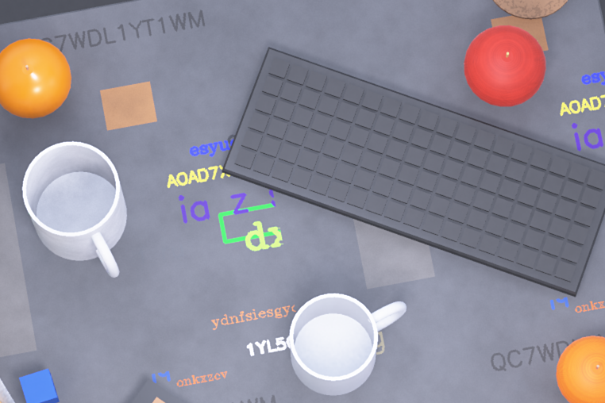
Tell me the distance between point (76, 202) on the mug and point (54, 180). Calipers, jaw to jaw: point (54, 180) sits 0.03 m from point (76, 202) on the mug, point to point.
0.03 m.
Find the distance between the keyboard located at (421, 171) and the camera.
2.93 m.
